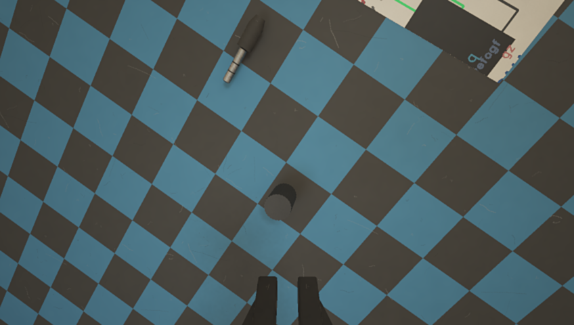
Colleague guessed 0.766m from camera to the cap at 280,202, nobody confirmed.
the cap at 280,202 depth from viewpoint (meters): 0.202
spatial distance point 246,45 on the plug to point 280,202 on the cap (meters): 0.124
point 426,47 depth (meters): 0.191
